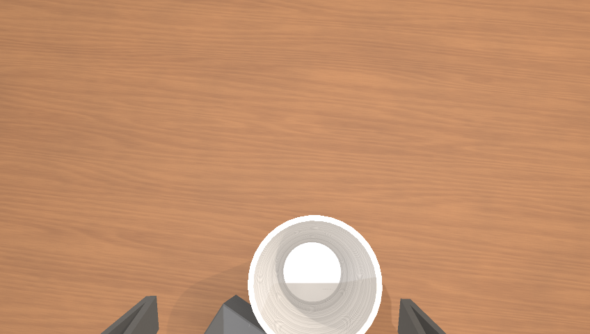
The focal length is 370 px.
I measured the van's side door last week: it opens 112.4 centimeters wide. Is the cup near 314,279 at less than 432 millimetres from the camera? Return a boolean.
True
